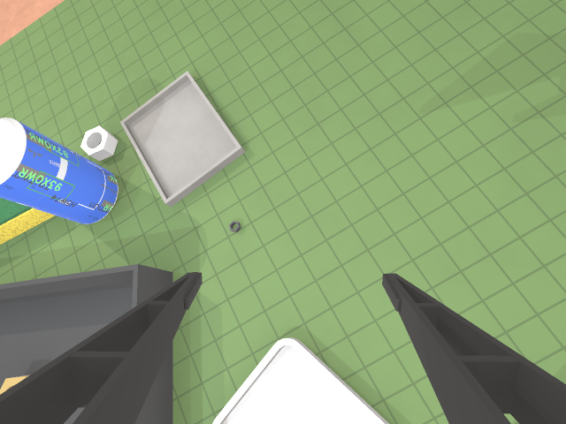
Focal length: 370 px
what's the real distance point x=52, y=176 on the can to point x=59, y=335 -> 16.7 cm
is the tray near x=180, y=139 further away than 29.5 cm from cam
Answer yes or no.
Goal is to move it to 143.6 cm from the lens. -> Yes
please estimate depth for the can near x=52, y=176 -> 33 cm
